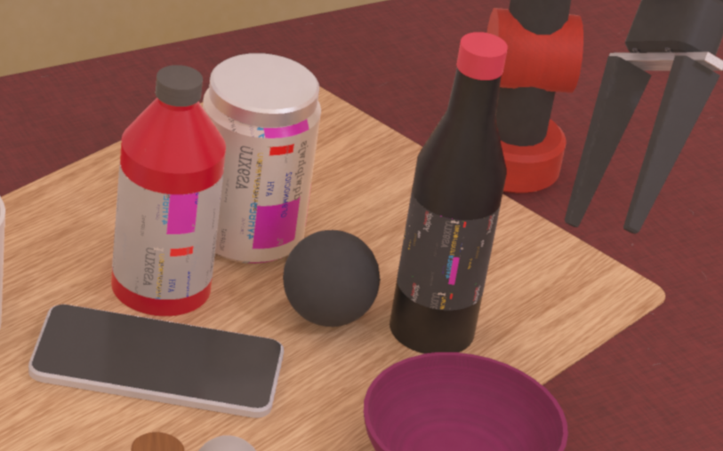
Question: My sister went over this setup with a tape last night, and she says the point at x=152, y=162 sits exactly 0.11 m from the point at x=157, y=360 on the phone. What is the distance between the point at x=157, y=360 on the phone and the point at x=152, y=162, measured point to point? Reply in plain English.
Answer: According to the information above, 0.11 m.

